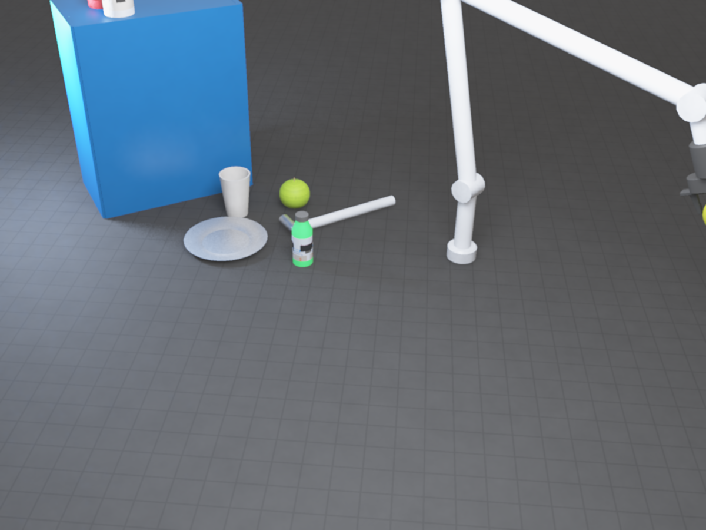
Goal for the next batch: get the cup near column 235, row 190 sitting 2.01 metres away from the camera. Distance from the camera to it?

2.1 metres.

